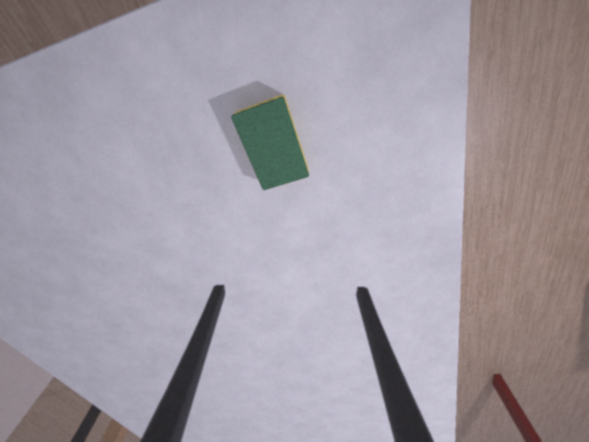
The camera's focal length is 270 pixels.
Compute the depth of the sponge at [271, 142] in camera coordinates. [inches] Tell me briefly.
I'd estimate 13.4in.
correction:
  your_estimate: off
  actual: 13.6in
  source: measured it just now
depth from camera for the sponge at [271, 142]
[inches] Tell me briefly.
13.6in, going by the figure you gave.
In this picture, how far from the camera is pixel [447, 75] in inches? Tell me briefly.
It's 12.8in away.
